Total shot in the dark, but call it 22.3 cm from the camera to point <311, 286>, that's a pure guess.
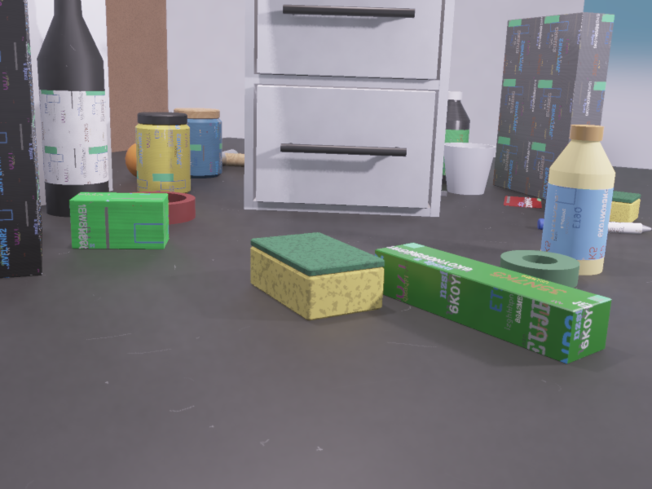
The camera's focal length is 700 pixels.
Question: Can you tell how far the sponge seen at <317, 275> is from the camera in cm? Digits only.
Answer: 51.1

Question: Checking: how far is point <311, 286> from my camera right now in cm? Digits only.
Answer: 51.1

